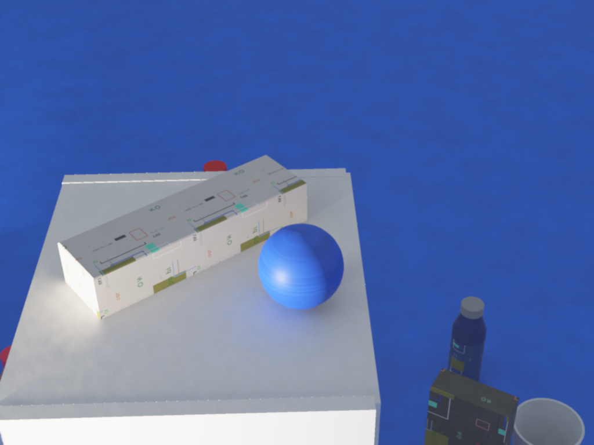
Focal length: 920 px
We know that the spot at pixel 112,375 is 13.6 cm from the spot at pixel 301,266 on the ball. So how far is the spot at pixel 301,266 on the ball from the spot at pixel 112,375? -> 13.6 cm.
